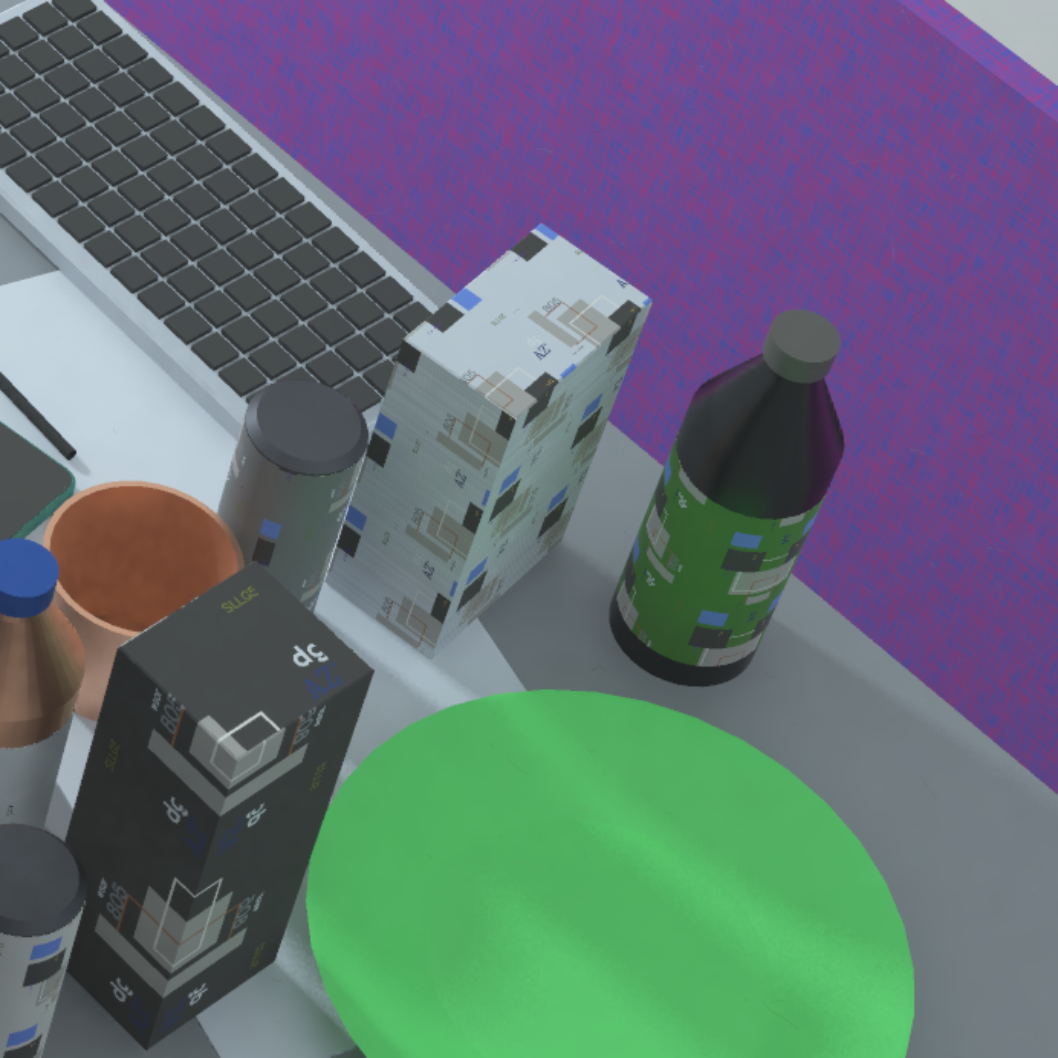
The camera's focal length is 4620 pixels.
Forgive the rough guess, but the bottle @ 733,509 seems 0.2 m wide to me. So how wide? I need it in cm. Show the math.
Depth ~ 199.1 cm
Edge pixels: (665, 464), (811, 527)
Apparent span = sqrt((811 - 665)**2 + (527 - 464)**2) = 159 px
True span = depth * apparent span / focal length = 199.1 * 159 / 4620 = 6.9 cm
